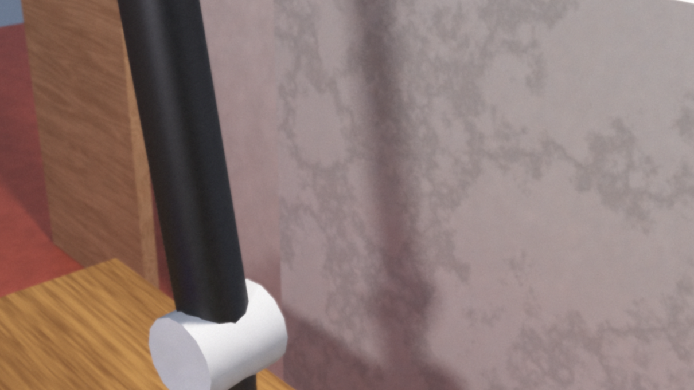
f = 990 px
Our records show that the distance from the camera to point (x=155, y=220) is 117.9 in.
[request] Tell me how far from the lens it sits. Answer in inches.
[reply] 117.9 in
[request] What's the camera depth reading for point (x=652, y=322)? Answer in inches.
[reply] 33.5 in
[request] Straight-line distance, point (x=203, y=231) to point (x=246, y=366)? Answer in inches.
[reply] 3.5 in
